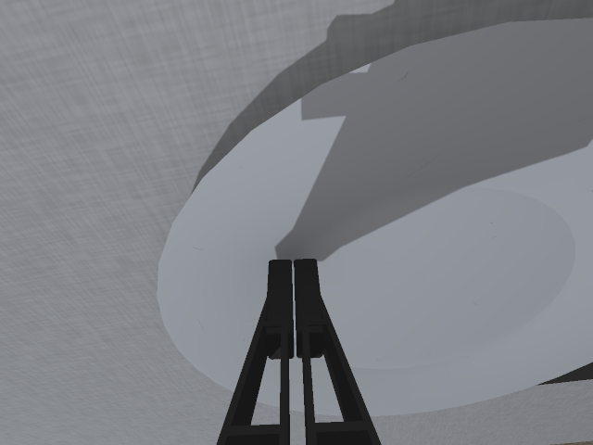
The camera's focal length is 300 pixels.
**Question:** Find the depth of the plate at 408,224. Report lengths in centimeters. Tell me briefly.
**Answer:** The camera is separated from the plate at 408,224 by 12.6 cm.

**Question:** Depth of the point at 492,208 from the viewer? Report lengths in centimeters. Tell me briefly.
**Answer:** The distance from the camera to the point at 492,208 is 12.2 cm.

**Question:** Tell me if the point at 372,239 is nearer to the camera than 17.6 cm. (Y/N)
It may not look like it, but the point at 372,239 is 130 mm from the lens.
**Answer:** Y.

